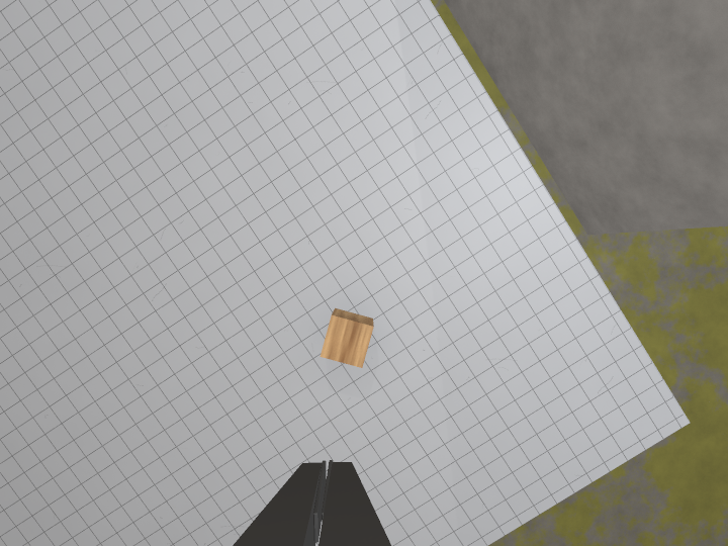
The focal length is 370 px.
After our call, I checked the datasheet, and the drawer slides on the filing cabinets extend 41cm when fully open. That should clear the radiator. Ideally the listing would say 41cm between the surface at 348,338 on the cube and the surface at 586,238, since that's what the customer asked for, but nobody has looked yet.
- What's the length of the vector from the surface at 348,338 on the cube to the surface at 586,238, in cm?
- ~85.1cm
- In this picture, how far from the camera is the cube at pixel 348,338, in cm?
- ~25.8cm
